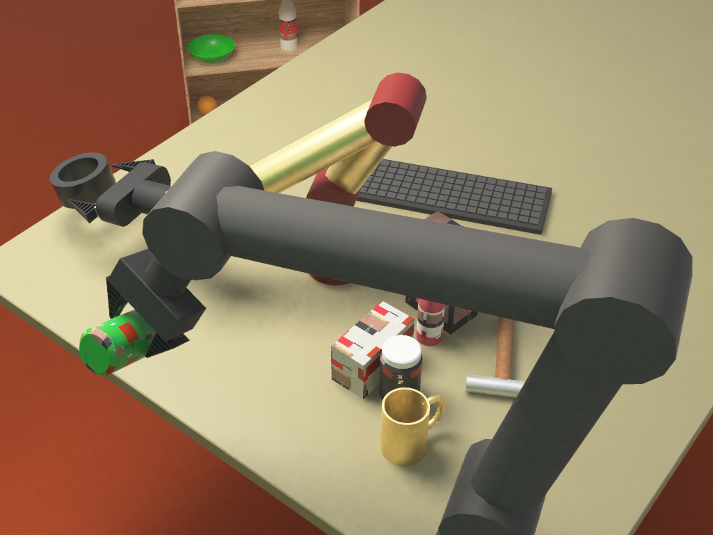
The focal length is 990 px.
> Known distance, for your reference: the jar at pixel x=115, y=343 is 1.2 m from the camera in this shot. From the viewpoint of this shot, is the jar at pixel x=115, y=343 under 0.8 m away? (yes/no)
no
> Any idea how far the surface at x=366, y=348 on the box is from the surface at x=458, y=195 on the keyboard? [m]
A string stretched from the surface at x=366, y=348 on the box to the surface at x=458, y=195 on the keyboard would measure 0.5 m.
